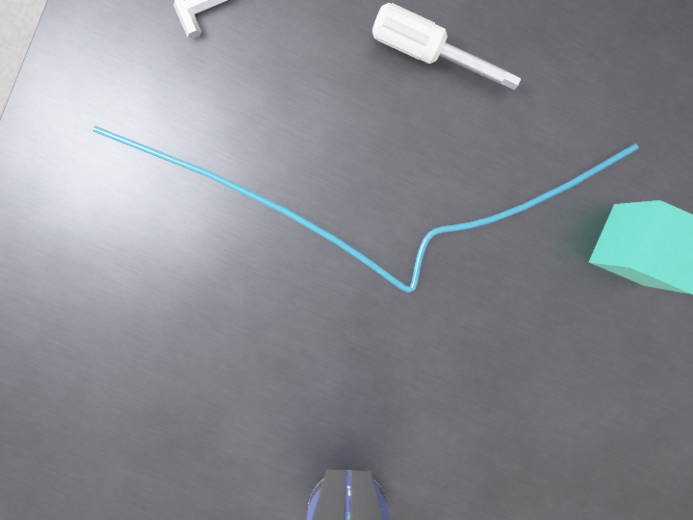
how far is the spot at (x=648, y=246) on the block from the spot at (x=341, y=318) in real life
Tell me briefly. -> 187 mm
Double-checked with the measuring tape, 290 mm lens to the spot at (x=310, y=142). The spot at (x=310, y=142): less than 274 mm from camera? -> No
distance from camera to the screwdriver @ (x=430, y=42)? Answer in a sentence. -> The depth is 268 mm.
